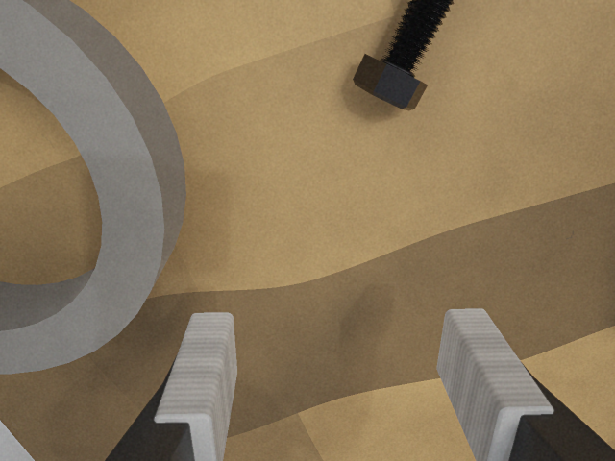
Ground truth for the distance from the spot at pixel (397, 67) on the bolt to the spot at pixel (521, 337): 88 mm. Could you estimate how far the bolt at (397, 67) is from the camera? Depth: 86 mm.
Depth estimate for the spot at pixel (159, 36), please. It's 92 mm away.
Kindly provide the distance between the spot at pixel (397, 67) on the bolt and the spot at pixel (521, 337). 88 mm
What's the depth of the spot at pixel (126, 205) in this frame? The camera is 87 mm from the spot at pixel (126, 205).
